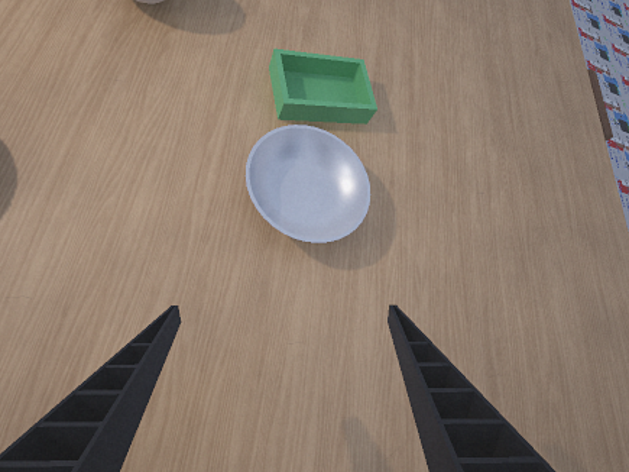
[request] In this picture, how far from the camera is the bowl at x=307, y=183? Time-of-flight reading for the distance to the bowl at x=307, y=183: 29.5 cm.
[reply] 29.5 cm
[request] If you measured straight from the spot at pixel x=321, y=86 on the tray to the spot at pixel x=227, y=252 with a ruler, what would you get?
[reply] about 18.7 cm
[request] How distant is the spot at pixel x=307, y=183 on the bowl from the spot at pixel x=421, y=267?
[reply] about 12.1 cm
